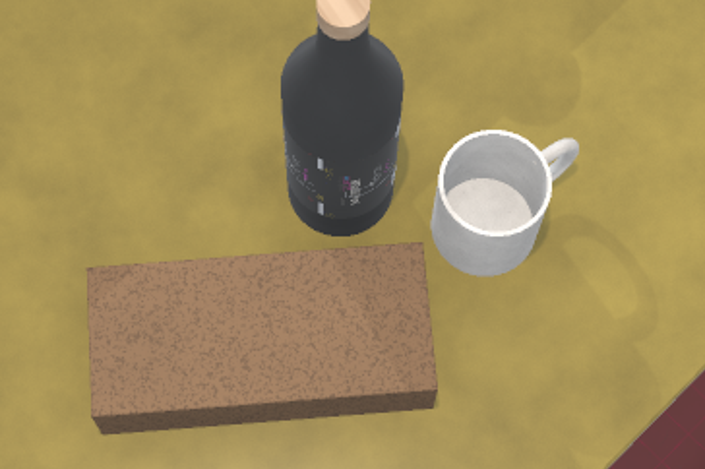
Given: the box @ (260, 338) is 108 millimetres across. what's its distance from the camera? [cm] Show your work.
Actual size = 10.8 cm (your figure)
Edge pixels: (253, 256), (266, 421)
Apparent size = √((266 − 253)² + (421 − 256)²) = 166 px
Focal length ≈ 1710 px
Distance from the camera = focal length × actual size / apparent size = 1710 × 10.8 / 166 = 111.3 cm
